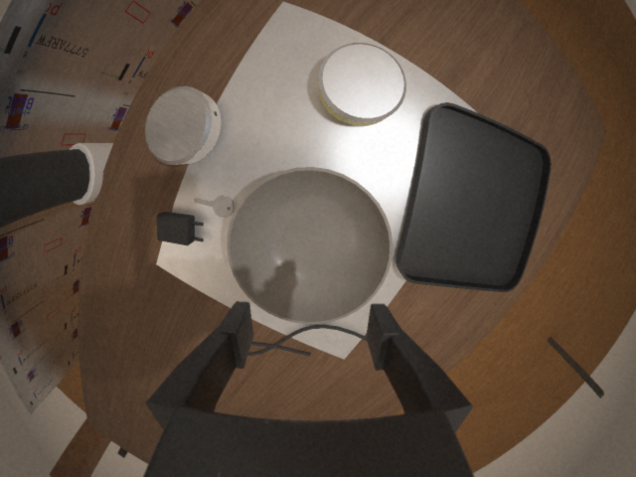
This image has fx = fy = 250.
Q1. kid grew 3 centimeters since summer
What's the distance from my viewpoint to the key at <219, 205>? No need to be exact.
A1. 27 centimeters

